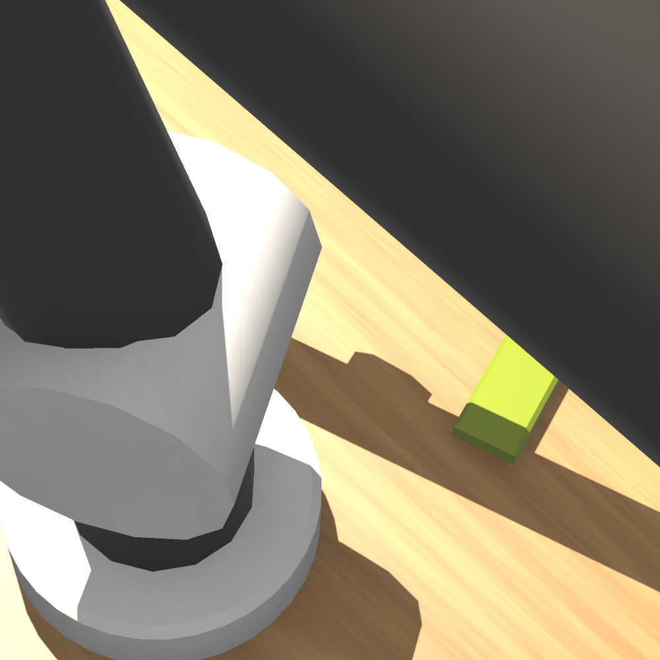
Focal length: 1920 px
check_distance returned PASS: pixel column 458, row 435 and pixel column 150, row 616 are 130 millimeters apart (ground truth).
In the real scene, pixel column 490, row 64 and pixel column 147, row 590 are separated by 379 millimeters, point to point.
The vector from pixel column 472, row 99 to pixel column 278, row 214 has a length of 283 millimeters.
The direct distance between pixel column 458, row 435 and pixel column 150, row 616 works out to 130 millimeters.
